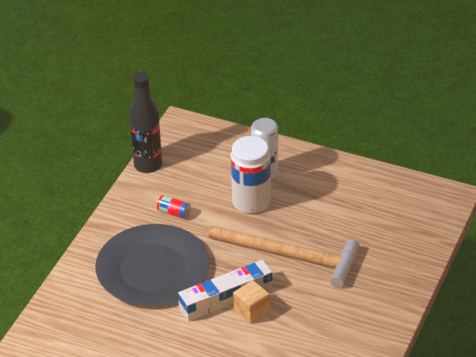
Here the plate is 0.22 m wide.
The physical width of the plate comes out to 0.22 m.
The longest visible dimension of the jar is 0.16 m.
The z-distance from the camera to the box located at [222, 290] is 3.03 m.
